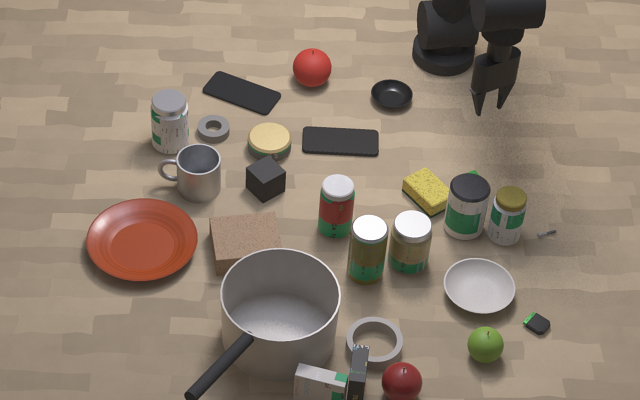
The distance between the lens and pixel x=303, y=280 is 2.35 m.
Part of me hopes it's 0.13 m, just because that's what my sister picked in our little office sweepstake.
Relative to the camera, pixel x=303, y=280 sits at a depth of 2.35 m.
